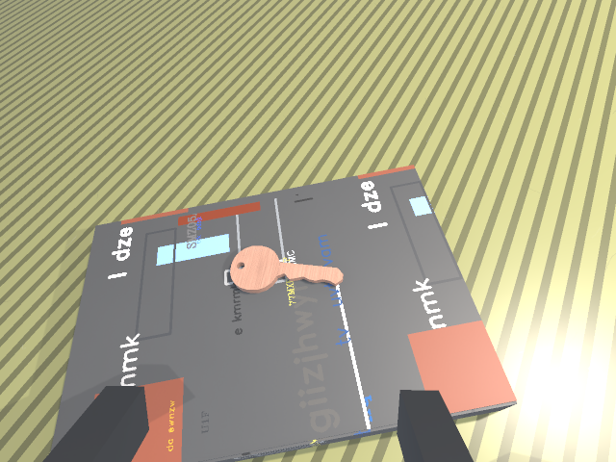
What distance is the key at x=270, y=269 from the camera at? 0.182 m
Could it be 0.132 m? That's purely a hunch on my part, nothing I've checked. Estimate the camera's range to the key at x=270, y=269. 0.182 m
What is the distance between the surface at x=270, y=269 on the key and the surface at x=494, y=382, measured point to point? 0.107 m
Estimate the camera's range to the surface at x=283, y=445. 0.143 m
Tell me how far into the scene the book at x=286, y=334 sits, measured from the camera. 0.167 m
